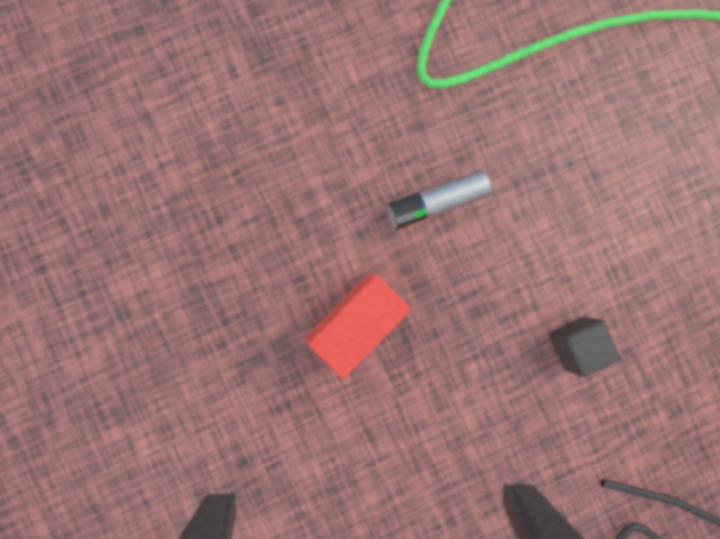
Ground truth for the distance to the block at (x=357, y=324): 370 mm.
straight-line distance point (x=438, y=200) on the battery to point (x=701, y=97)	226 mm.
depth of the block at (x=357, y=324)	370 mm.
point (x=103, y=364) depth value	385 mm.
